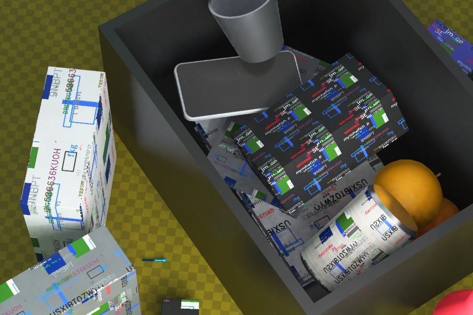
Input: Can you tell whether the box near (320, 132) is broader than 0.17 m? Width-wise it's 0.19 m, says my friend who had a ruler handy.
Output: Yes.
